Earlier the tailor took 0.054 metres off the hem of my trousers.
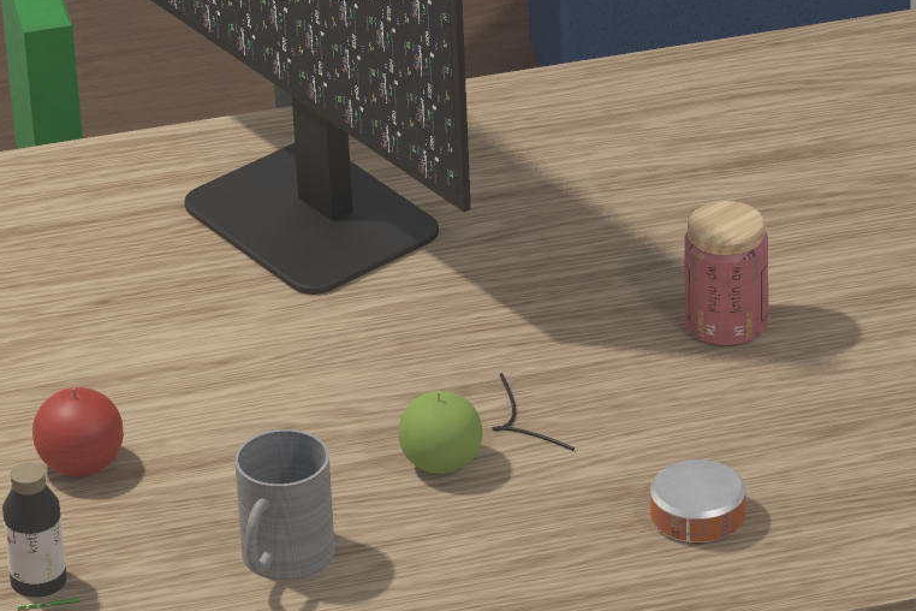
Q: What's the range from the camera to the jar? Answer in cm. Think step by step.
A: True size ≈ 13.5 cm
Edges: (726, 201), (726, 345)
Apparent size = 345 − 201 = 144 px
Focal length ≈ 5050 px
Depth = focal length × true size ÷ apparent size = 5050 × 13.5 ÷ 144 = 473.4 cm
